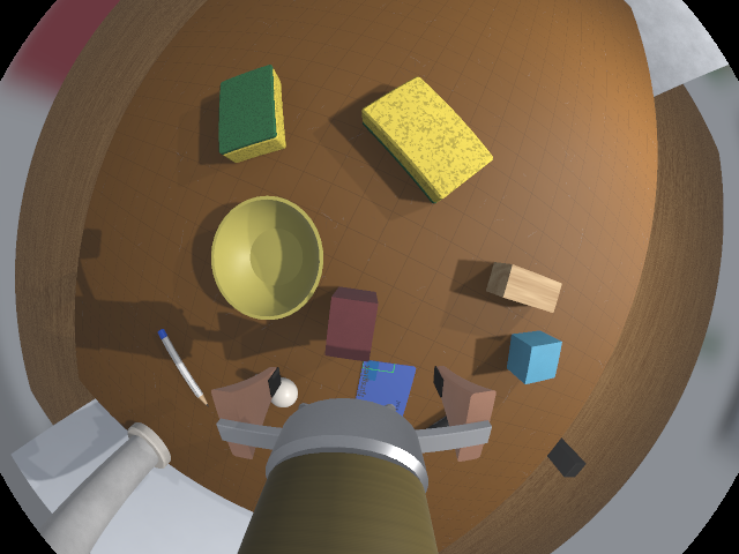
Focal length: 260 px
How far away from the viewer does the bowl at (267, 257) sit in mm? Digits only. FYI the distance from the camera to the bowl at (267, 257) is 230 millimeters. 230
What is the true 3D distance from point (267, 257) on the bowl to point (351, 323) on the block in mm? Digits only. 106
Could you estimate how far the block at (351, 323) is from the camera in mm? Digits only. 188
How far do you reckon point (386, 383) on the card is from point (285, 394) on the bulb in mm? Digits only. 100
